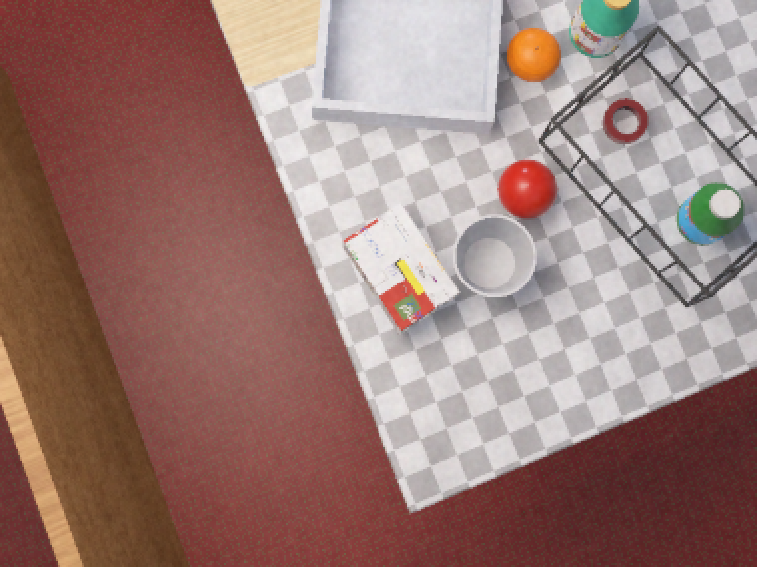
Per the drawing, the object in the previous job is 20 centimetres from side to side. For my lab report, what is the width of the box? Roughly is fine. Around 8 centimetres
